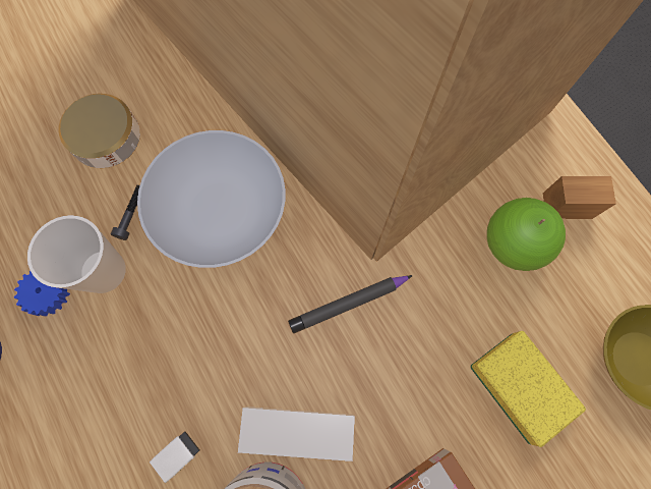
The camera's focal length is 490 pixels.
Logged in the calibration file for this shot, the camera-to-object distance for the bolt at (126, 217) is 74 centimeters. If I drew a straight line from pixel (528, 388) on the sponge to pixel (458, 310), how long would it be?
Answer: ~14 centimeters
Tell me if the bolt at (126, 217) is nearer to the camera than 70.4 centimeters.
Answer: No
